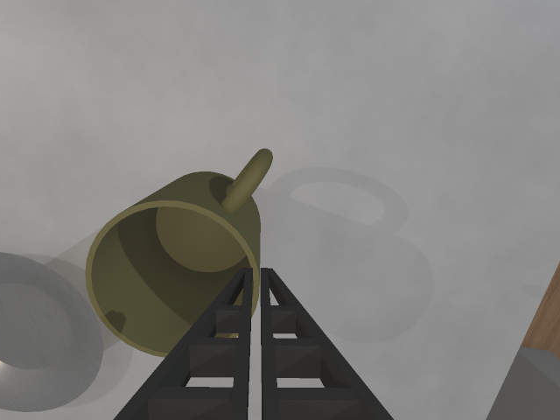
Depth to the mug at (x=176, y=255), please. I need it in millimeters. 252 millimeters.
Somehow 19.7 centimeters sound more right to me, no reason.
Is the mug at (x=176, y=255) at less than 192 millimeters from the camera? No.
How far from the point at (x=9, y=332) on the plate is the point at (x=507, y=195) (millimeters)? 437 millimeters.
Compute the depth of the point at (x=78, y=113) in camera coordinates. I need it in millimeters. 223 millimeters.
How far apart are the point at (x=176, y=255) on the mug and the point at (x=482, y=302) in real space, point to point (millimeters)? 266 millimeters.
